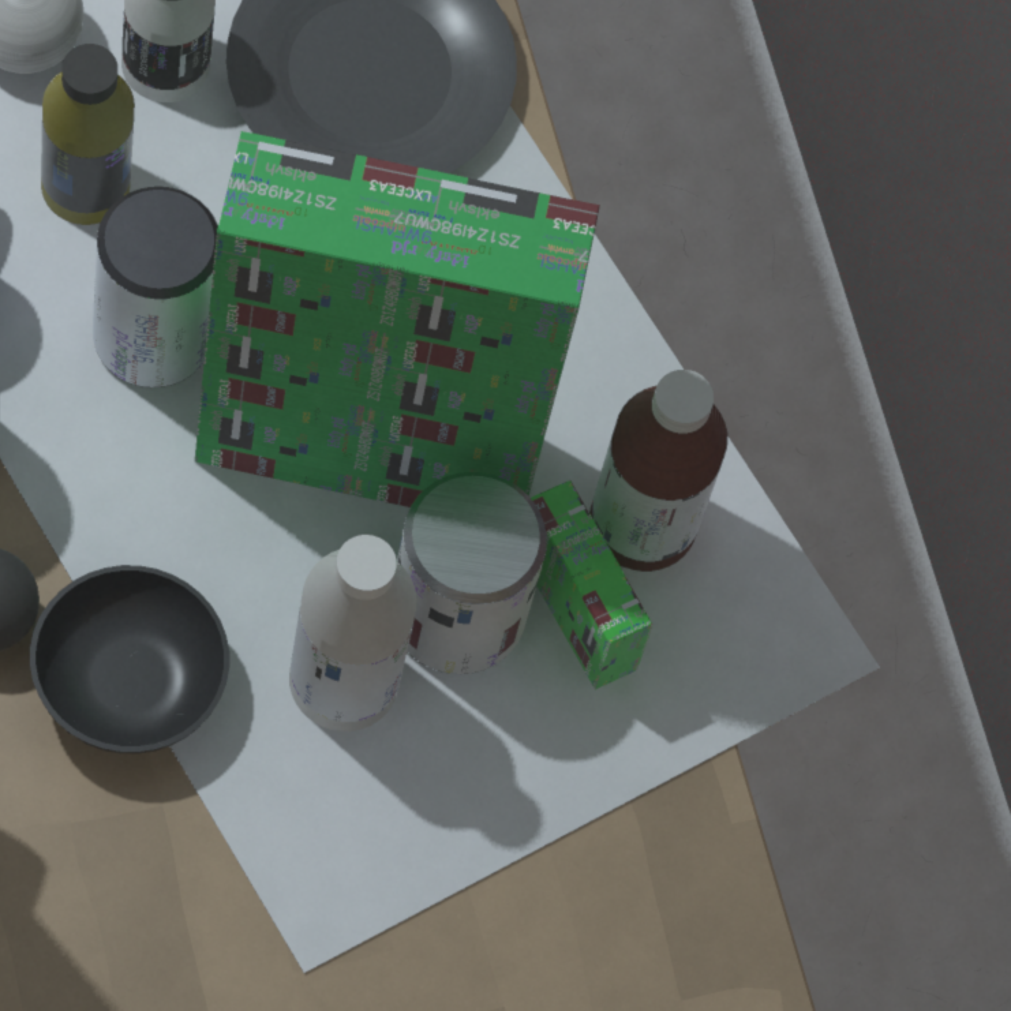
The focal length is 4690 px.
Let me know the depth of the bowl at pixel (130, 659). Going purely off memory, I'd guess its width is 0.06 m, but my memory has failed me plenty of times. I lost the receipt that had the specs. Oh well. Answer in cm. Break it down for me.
Physical span: about 10.5 cm
Endpoints: (30, 659), (228, 659)
Apparent span = 228 - 30 = 198 px
Distance = focal length * physical span / apparent span = 4690 * 10.5 / 198 = 248.7 cm
